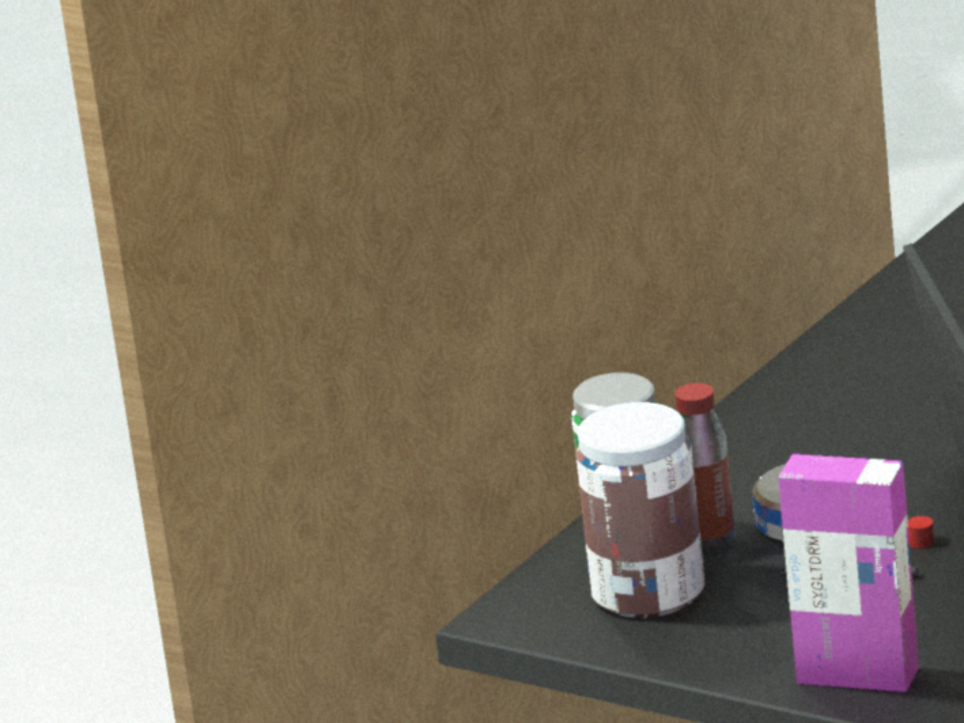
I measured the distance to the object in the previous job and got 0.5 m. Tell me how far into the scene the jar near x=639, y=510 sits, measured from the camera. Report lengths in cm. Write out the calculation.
Real size ≈ 8.7 cm
Edge pixels: (583, 515), (697, 504)
Apparent size = √((697 − 583)² + (515 − 504)²) = 115 px
Focal length ≈ 5060 px
Distance from the camera = focal length × real size / apparent size = 5060 × 8.7 / 115 = 382.8 cm
